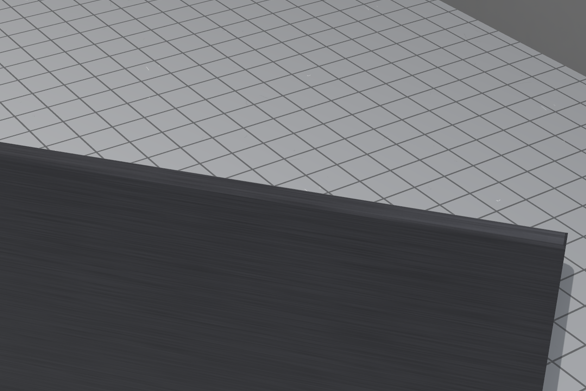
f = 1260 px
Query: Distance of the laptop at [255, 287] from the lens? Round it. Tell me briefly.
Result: The camera is 21 inches from the laptop at [255, 287].
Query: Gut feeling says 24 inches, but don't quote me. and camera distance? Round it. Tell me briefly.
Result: Its depth is about 21 inches.
